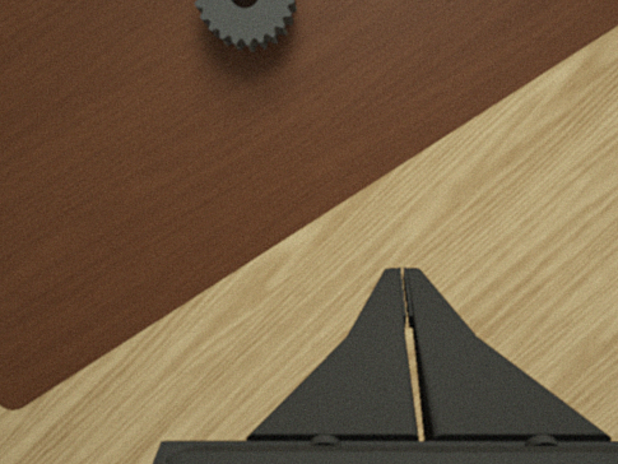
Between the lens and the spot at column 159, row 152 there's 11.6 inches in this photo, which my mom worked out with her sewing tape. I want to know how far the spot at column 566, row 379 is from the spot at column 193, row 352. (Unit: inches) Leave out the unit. 9.9
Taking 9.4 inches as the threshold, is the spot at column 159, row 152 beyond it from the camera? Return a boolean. true
